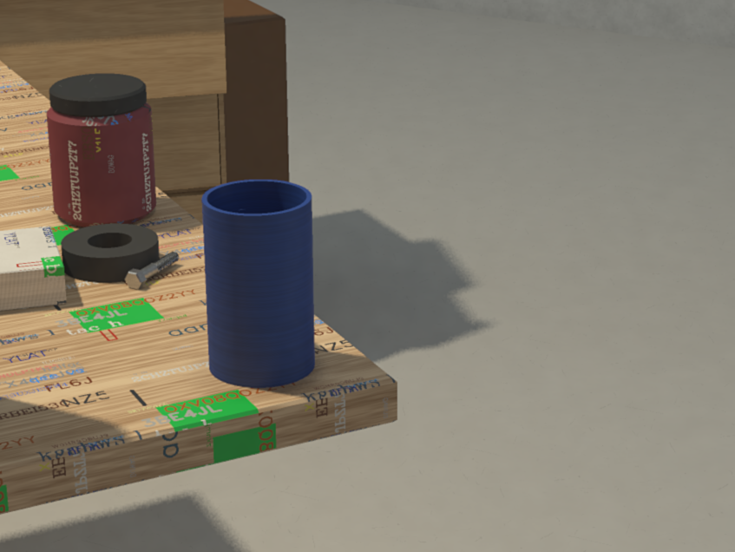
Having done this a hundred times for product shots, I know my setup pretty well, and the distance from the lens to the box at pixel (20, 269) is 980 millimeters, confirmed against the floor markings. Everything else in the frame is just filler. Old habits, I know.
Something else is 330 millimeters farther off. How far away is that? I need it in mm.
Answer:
1310
